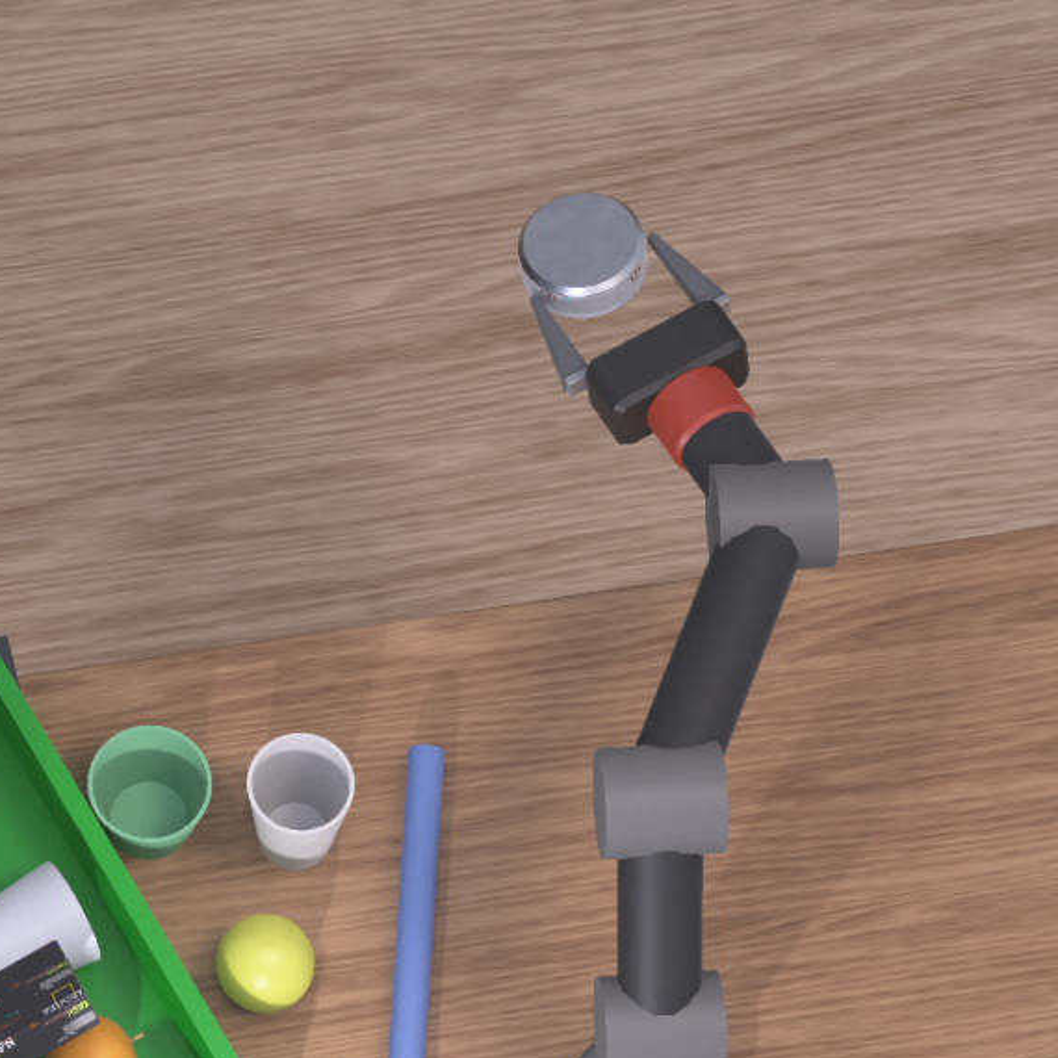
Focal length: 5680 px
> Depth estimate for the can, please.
3.79 m
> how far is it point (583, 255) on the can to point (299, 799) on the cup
0.42 m
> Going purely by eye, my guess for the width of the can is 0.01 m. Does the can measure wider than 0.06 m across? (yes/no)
Yes
